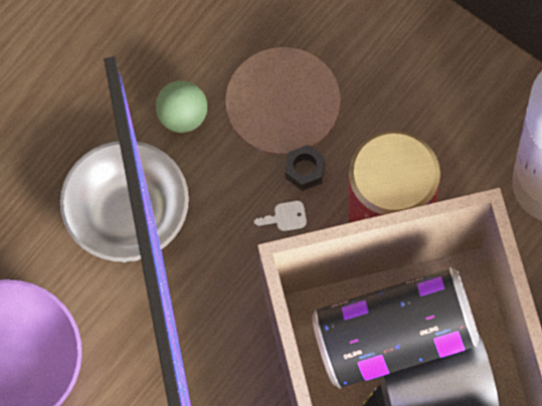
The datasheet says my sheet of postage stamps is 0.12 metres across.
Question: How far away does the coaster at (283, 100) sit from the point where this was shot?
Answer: Roughly 1.91 metres from the viewpoint.

